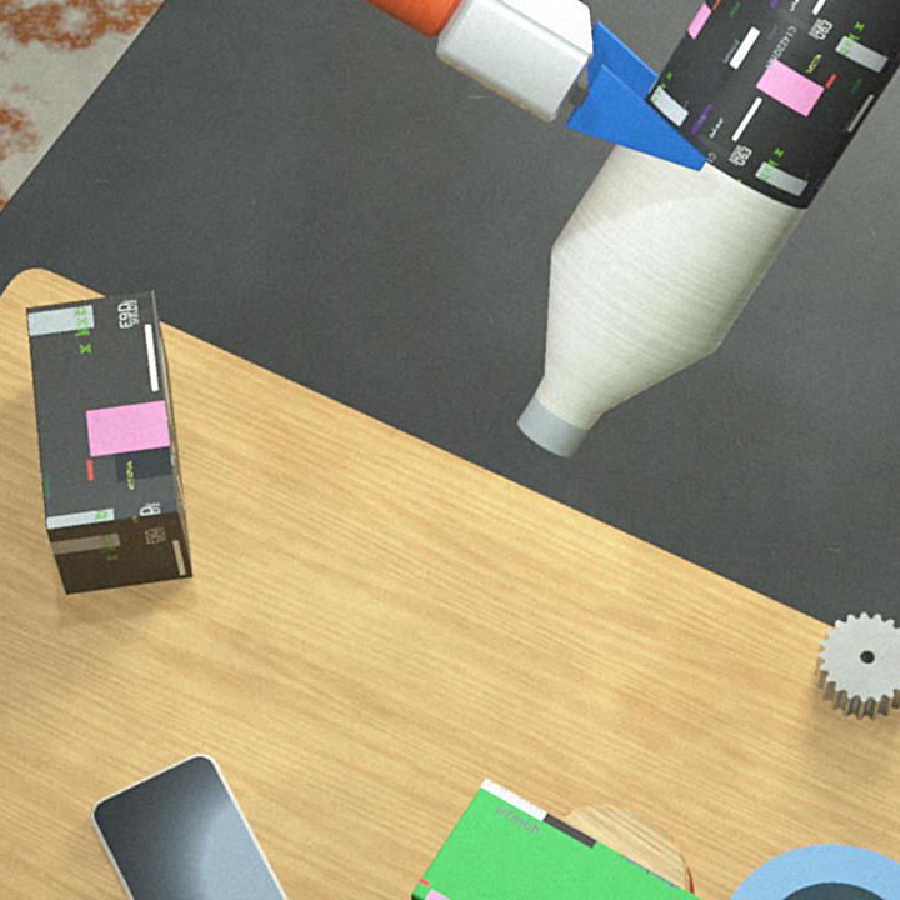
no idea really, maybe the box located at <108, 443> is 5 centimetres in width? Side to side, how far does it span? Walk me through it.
Distance ≈ 157.4 cm
Edges: (39, 450), (175, 435)
Apparent size = sqrt((175 - 39)^2 + (450 - 435)^2) = 137 px
Focal length ≈ 3100 px
Actual size = distance * apparent size / focal length = 157.4 * 137 / 3100 = 7.0 cm
